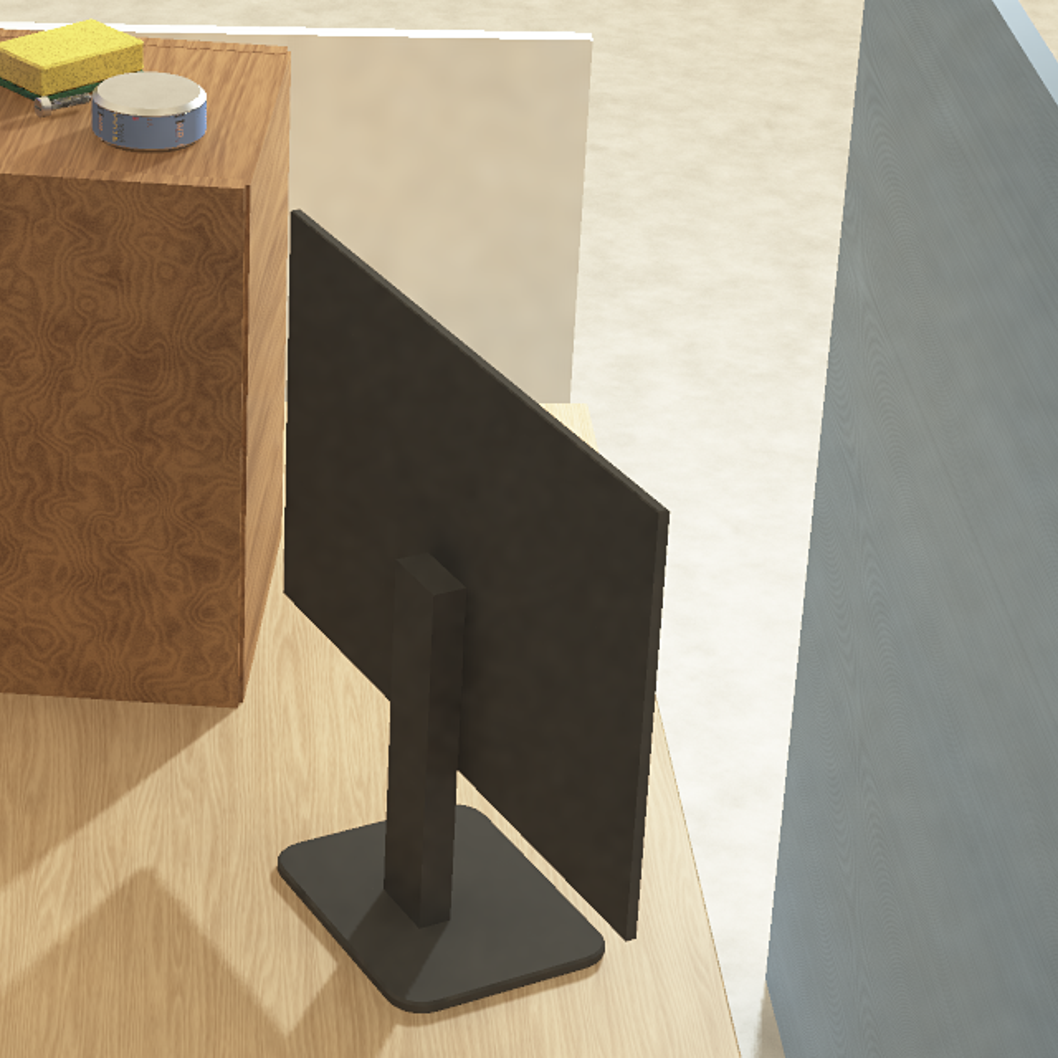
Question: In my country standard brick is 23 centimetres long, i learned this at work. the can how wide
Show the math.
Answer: Depth ≈ 253.5 cm
Endpoints: (93, 113), (205, 113)
Apparent size = 205 − 93 = 112 px
Focal length ≈ 3420 px
Real size = depth × apparent size / focal length = 253.5 × 112 / 3420 = 8.3 cm
